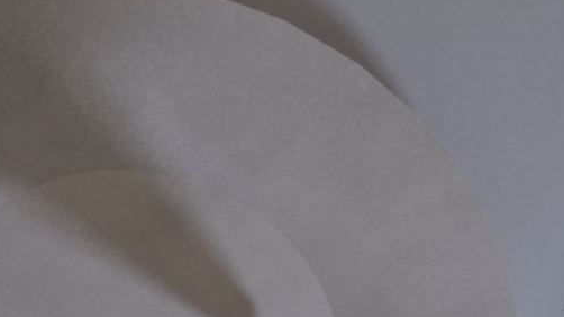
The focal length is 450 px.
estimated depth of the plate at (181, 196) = 10.5 cm
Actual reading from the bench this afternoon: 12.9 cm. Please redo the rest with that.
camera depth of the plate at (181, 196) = 12.9 cm
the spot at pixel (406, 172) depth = 11.5 cm
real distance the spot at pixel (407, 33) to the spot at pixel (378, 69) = 1.2 cm
